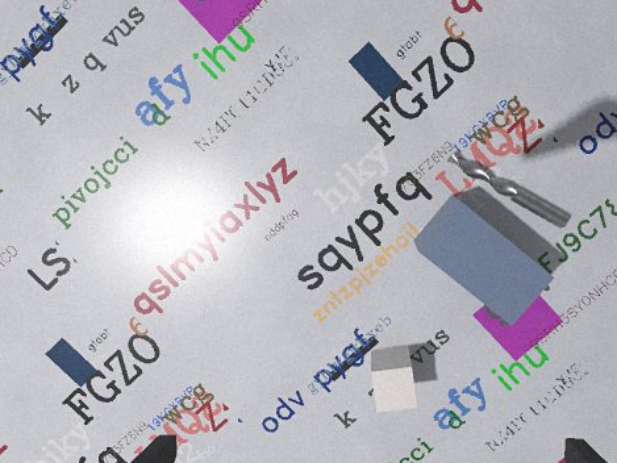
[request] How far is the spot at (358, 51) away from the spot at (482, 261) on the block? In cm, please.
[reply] The segment joining the spot at (482, 261) on the block and the spot at (358, 51) has a length of 19.7 cm.
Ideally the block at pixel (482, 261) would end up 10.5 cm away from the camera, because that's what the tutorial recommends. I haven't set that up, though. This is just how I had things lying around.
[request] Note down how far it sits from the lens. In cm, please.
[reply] The block at pixel (482, 261) has a depth from the camera of 36.9 cm.
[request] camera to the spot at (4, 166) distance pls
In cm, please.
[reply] The range from the camera to the spot at (4, 166) is 44.7 cm.
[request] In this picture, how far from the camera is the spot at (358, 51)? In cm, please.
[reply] The camera depth at the spot at (358, 51) is 39.2 cm.
